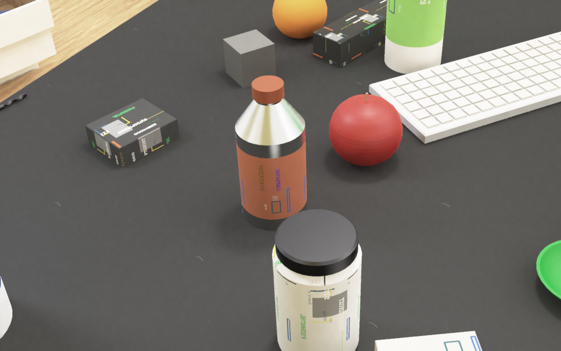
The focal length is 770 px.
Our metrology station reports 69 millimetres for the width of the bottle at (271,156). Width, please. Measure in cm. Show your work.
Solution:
Actual span ≈ 6.9 cm (from the question)
Answer: 6.9 cm
